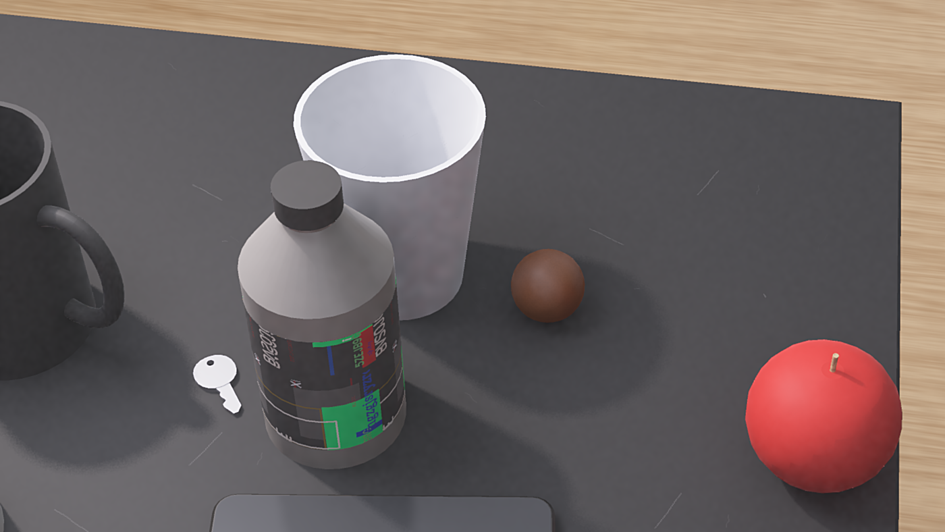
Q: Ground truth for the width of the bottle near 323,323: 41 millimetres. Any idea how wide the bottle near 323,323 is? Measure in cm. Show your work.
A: Actual span ≈ 4.1 cm (your figure)
No estimate is needed, so the answer is 4.1 cm.
